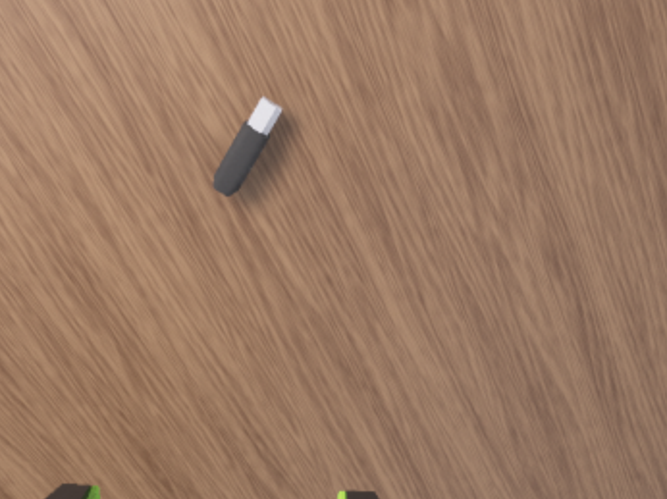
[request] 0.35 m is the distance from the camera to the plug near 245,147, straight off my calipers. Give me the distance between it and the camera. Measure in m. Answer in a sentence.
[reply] The scene depth at the plug near 245,147 is 0.35 m.
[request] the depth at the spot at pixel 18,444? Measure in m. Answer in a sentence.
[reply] Relative to the camera, the spot at pixel 18,444 sits at a depth of 0.428 m.
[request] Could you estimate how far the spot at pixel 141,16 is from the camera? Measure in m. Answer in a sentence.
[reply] Measured from the camera, the spot at pixel 141,16 is 0.34 m away.
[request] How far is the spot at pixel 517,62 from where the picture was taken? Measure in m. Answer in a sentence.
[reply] The range from the camera to the spot at pixel 517,62 is 0.355 m.
